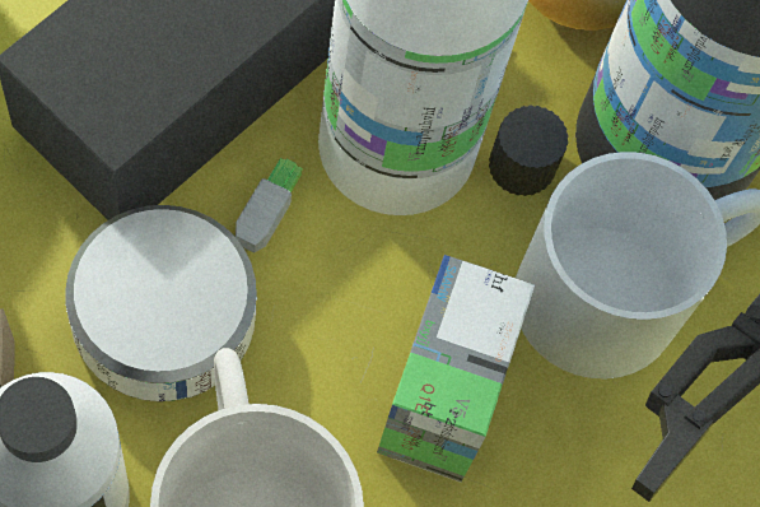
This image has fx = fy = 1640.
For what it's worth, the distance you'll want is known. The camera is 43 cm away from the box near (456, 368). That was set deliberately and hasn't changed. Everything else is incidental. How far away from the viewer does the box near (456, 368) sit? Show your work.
Depth = 43.0 cm (from the question)
Answer: 43.0 cm
